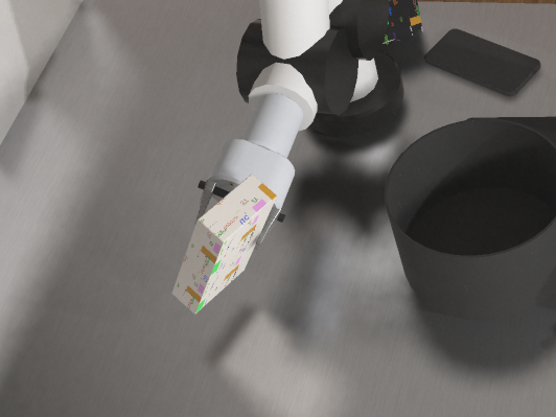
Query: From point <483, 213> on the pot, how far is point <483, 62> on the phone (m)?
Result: 0.25 metres
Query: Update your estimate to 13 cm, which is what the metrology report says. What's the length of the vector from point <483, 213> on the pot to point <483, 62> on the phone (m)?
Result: 0.13 metres
